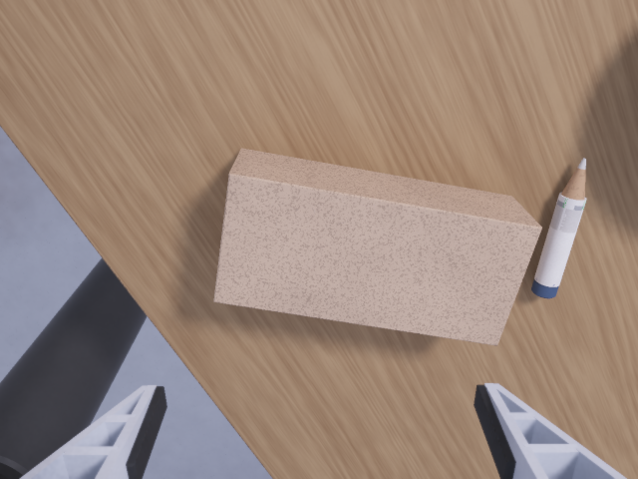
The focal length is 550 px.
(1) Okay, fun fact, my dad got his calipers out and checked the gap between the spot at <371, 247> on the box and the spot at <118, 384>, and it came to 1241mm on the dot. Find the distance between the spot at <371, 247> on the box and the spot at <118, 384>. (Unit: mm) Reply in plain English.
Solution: It comes to 1241mm.
